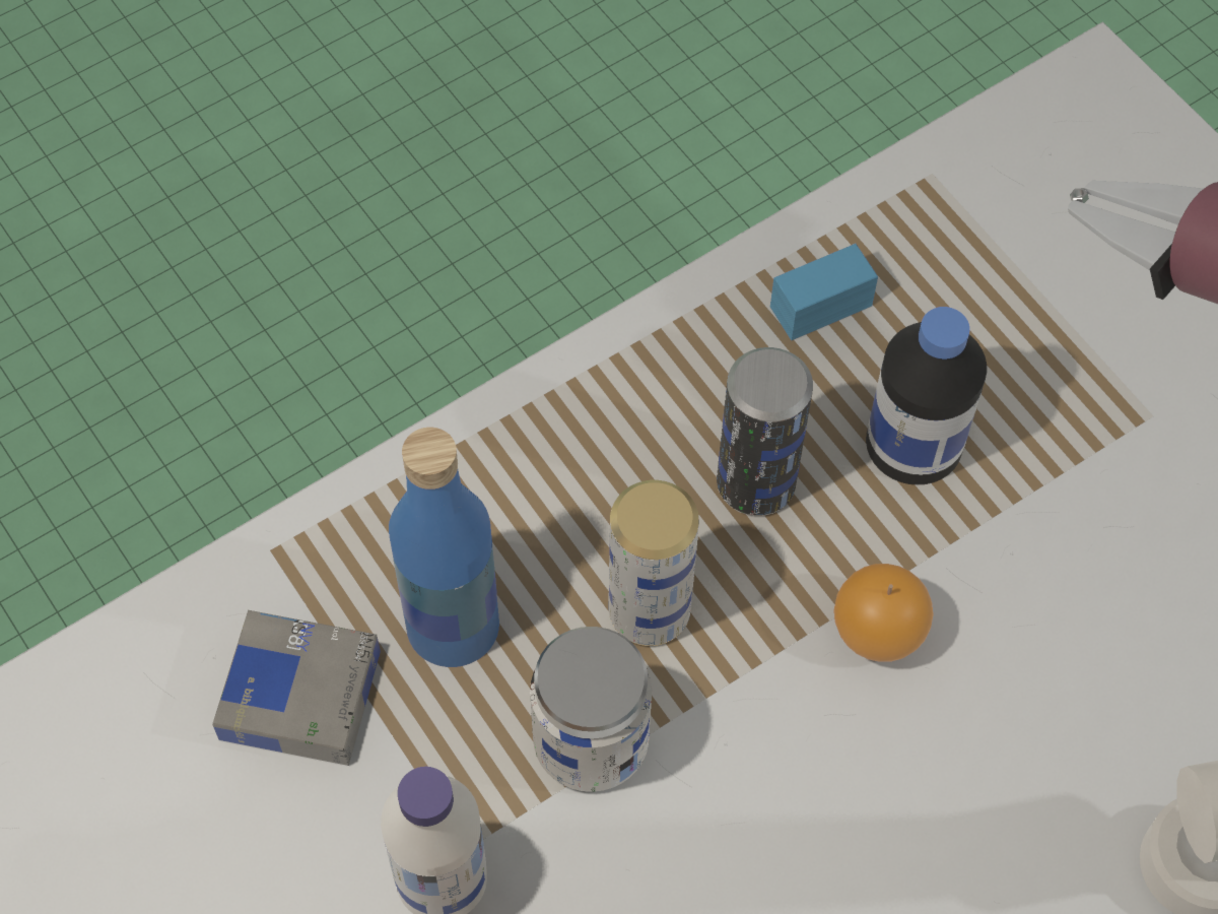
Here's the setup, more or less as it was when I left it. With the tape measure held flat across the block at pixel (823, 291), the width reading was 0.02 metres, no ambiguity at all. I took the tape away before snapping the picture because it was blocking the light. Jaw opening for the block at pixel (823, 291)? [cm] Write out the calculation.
Physical size = 2.0 cm (from the question)
No estimate is needed, so the answer is 2.0 cm.
